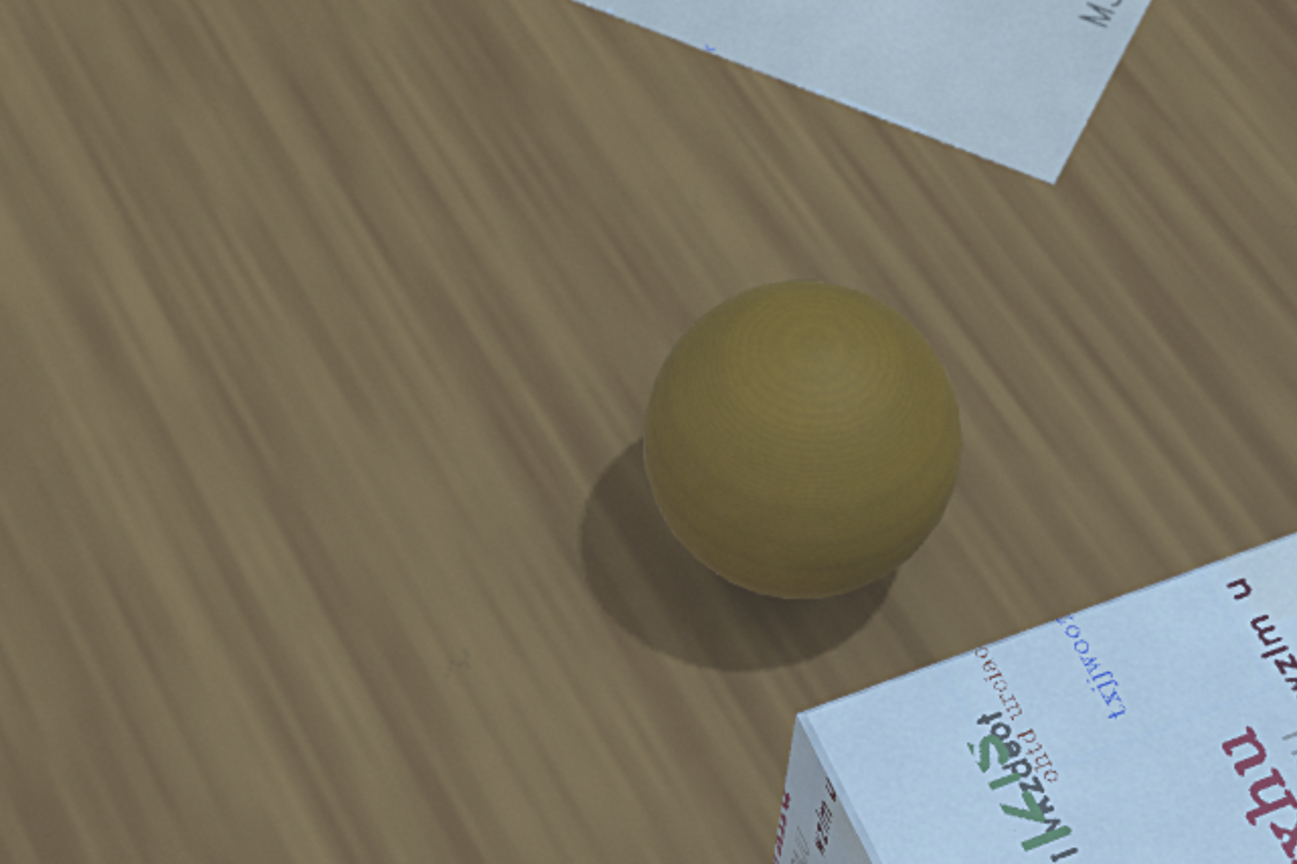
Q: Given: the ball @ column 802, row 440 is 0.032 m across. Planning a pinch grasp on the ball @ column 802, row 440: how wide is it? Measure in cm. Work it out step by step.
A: True span ≈ 3.2 cm, as given
So the width is 3.2 cm.
